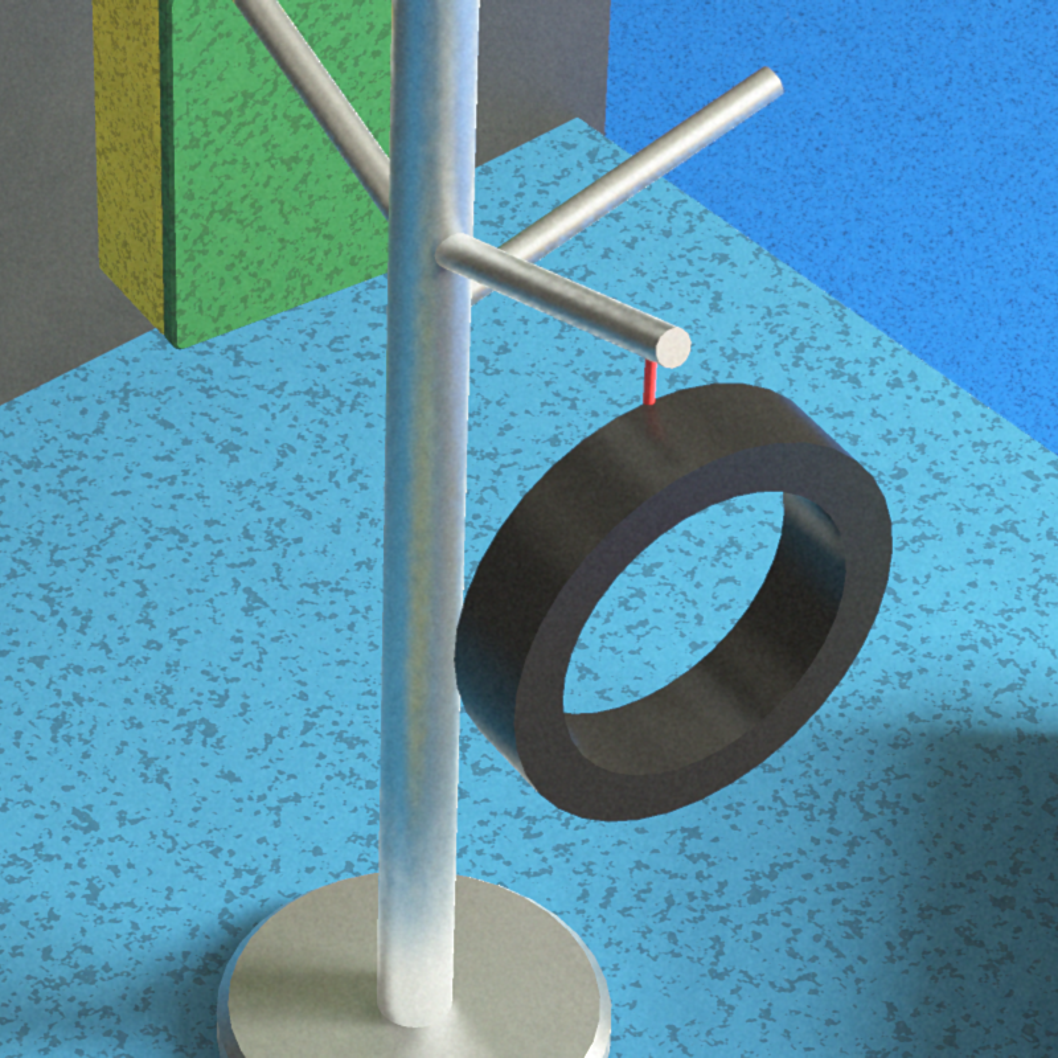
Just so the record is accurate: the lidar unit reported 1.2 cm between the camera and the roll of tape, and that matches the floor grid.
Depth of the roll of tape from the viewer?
Roughly 1.23m. The 1.2 cm figure must have the wrong number or unit.
